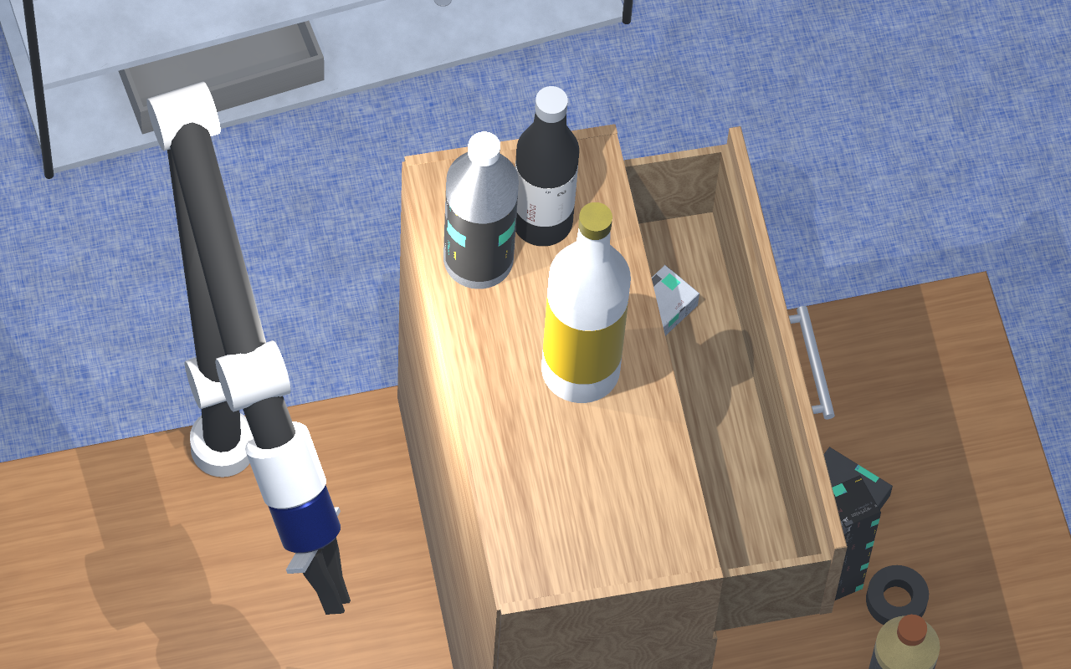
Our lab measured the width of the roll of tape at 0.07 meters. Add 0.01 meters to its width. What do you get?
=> 0.08 meters
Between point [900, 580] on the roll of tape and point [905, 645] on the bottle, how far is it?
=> about 0.18 meters
